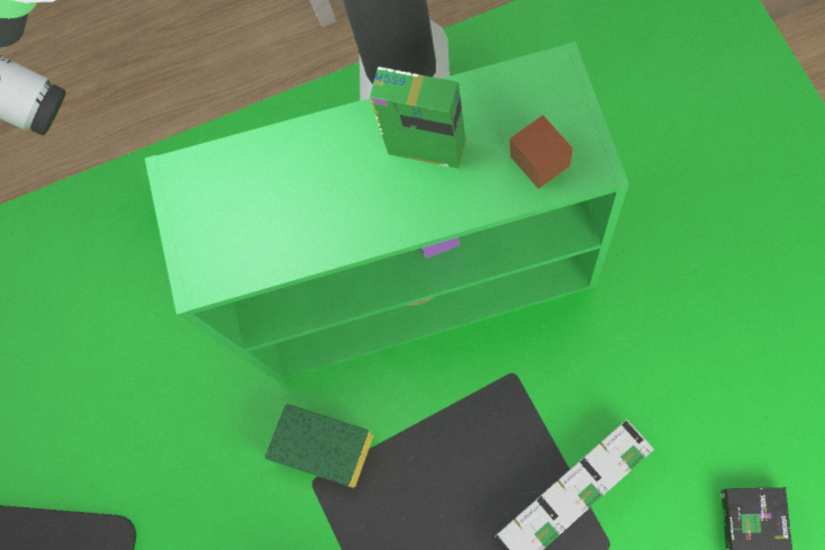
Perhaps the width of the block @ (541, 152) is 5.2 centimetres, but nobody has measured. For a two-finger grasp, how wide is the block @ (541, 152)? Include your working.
Distance from the camera ~ 70.1 cm
Opposite edges: (520, 168), (560, 134)
Size in pixels = sqrt((560 - 520)**2 + (168 - 134)**2) = 52 px
Focal length ~ 810 px
Real size = distance from the camera * size in pixels / focal length = 70.1 * 52 / 810 = 4.5 cm
